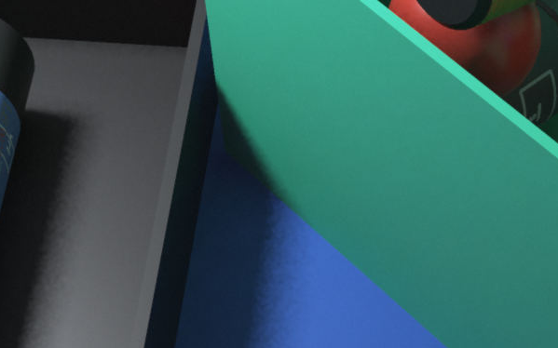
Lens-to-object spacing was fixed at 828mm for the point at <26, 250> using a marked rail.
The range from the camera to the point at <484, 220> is 699mm.
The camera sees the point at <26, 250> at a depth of 828mm.
